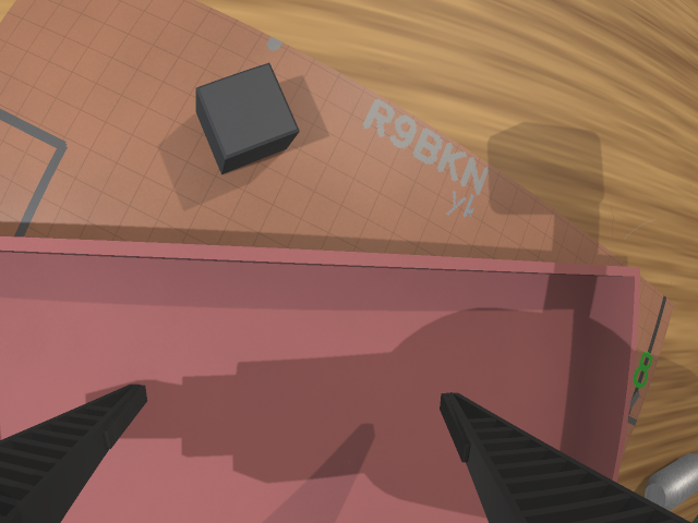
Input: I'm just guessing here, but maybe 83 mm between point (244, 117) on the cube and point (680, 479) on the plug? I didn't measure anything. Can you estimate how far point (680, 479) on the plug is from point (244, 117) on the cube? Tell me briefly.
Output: The distance is about 263 mm.
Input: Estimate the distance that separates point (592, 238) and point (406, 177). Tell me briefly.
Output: Estimated: 93 mm.
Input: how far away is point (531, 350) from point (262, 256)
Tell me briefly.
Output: approx 114 mm
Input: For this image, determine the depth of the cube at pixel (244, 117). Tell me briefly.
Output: 122 mm, roughly.
